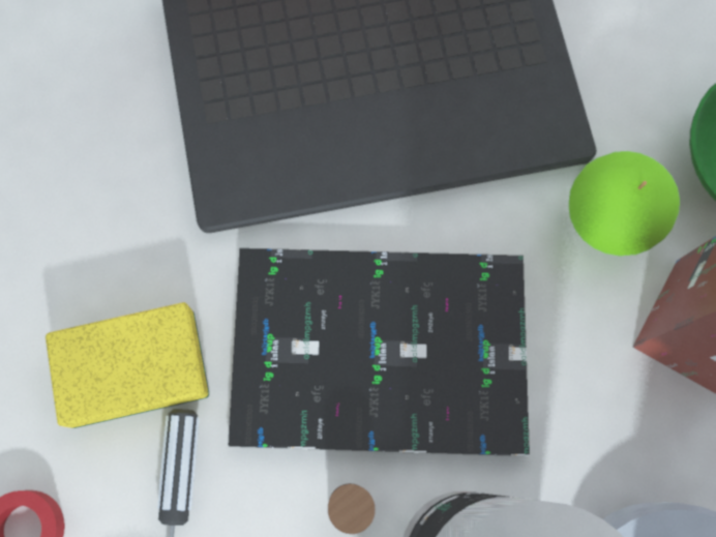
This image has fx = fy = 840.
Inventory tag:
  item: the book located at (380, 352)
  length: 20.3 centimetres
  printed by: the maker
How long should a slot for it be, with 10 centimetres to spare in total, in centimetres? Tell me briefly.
That comes to 30.3 centimetres.

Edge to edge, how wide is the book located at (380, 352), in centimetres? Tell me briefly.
13.9 centimetres

